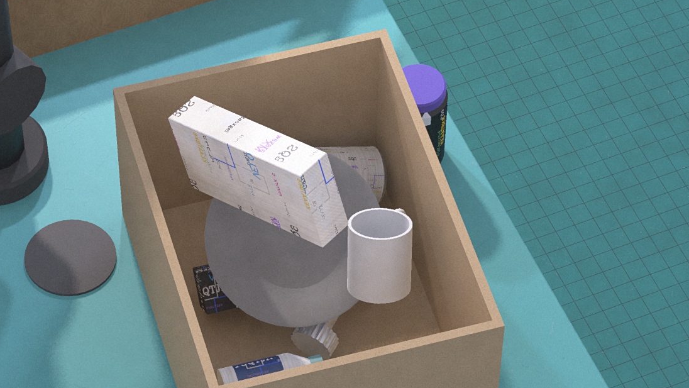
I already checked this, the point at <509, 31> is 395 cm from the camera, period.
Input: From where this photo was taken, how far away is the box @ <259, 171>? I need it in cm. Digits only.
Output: 266
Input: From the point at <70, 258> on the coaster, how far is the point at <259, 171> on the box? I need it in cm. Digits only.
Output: 31
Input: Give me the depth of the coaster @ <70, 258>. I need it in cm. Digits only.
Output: 289
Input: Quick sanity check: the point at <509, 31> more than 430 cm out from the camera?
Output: no
